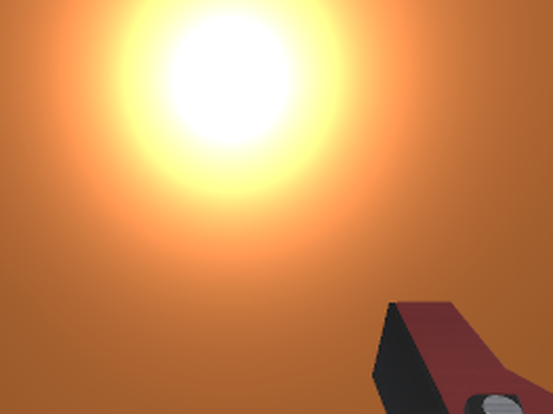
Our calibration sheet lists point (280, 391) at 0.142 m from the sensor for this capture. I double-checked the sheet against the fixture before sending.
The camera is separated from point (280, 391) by 0.142 m.
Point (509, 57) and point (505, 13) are 0.007 m apart.
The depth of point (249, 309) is 0.129 m.
